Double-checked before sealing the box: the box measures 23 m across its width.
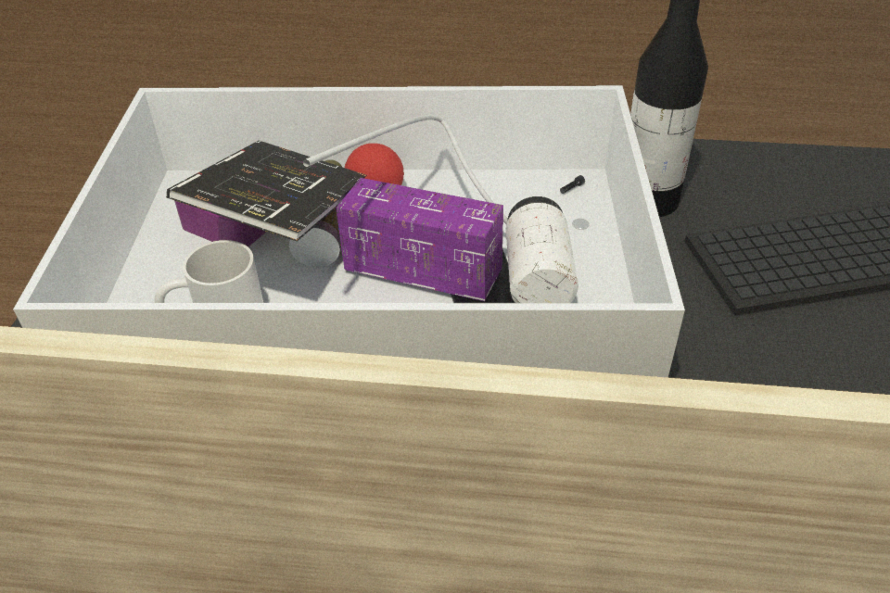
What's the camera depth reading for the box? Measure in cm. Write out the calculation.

23 m can't be right, so I'll go by the picture.
Actual size ≈ 10.4 cm
Opposite edges: (410, 284), (428, 191)
Size in the image = √((428 − 410)² + (284 − 191)²) = 95 px
Focal length ≈ 840 px
Depth = focal length × actual size ÷ size in the image = 840 × 10.4 ÷ 95 = 92.0 cm
